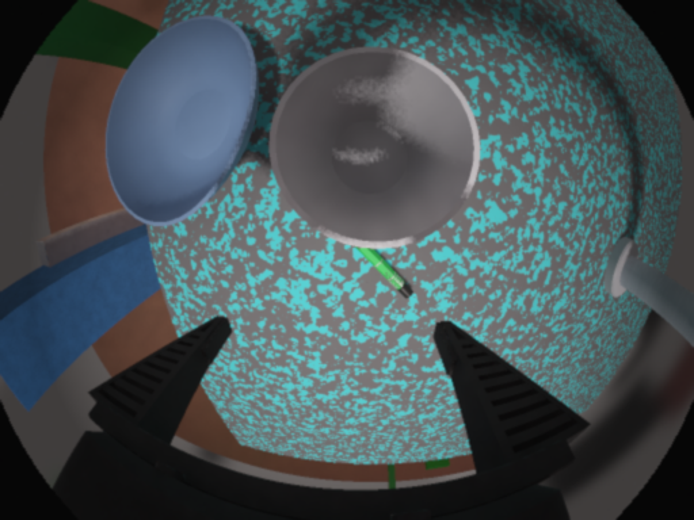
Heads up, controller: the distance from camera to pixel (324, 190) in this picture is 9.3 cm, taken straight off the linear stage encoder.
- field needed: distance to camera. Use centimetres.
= 9.3
